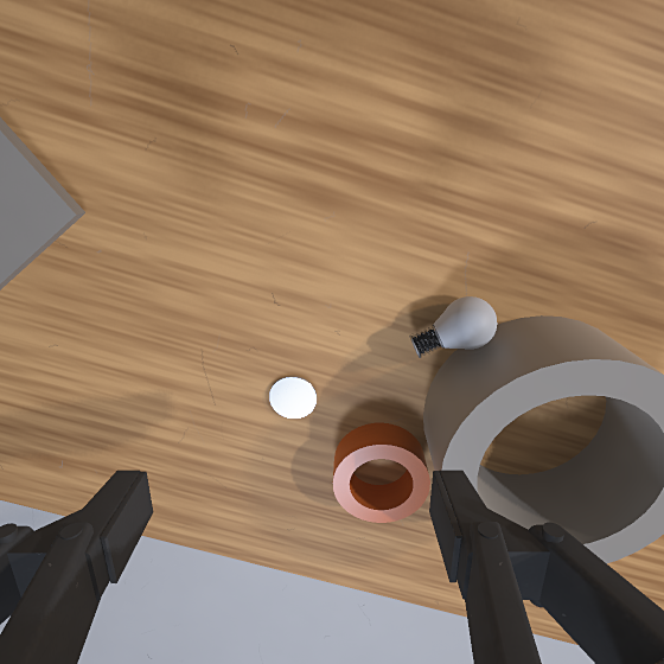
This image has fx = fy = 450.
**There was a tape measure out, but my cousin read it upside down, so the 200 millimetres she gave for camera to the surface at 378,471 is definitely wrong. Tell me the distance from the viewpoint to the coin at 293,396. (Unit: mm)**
Maybe 226 millimetres.

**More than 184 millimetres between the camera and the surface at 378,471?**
Yes.

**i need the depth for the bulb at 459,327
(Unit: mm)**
That's 189 millimetres.

